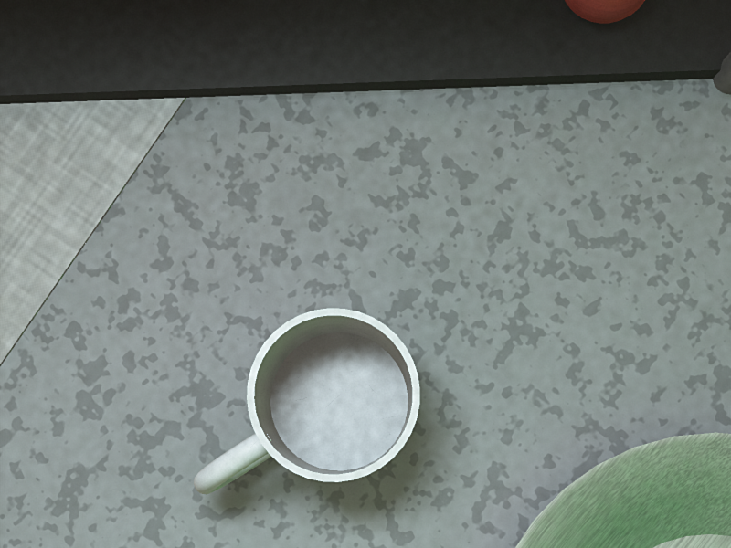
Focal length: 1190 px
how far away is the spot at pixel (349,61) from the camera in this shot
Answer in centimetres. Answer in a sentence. The spot at pixel (349,61) has a depth from the camera of 56.9 centimeters.
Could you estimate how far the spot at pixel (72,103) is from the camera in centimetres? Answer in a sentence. Seen from the camera, the spot at pixel (72,103) lies at a depth of 58.2 centimeters.
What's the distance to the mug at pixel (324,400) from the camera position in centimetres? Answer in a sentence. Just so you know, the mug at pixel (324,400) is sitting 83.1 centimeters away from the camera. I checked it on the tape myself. The depth of the mug at pixel (324,400) is 83.1 centimeters.
